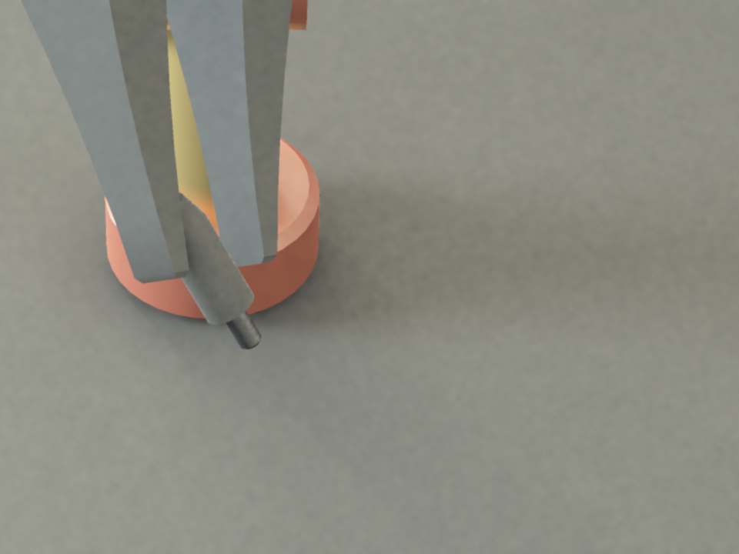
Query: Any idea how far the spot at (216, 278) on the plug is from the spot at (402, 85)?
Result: Roughly 621 mm.
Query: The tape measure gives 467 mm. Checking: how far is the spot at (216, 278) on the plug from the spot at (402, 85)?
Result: Straight line: 467 mm.
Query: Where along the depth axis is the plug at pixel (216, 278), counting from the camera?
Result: Depth: 586 mm.
